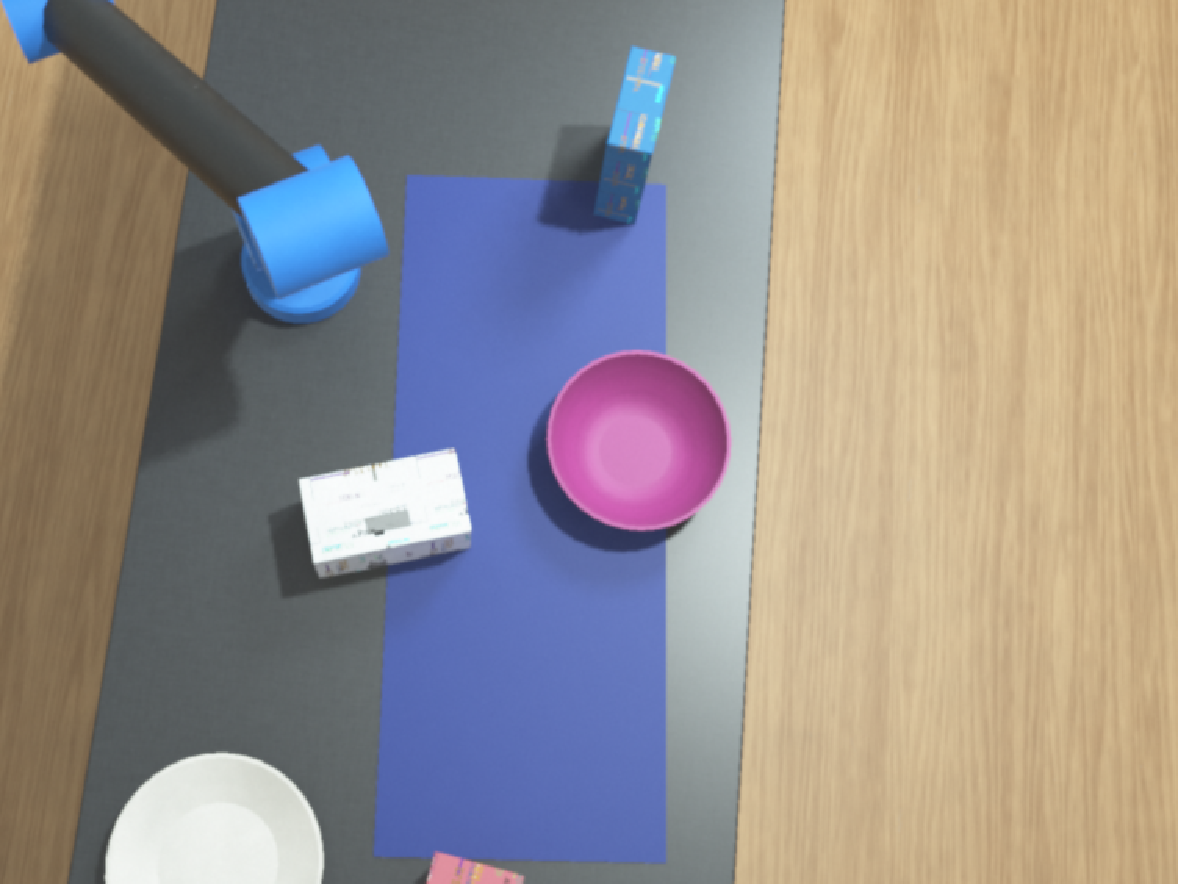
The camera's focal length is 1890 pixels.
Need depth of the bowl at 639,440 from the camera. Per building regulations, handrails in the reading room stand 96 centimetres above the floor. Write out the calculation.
Real span: about 15.1 cm
Edges: (548, 440), (729, 440)
Span in the image = 729 - 548 = 181 px
Depth = focal length * real span / span in the image = 1890 * 15.1 / 181 = 157.7 cm
